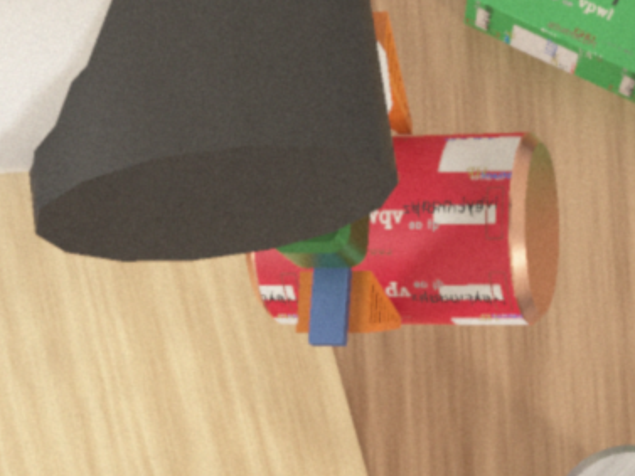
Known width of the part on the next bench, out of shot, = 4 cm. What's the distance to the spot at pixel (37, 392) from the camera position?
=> approx. 96 cm
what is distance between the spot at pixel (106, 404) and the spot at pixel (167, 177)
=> approx. 45 cm
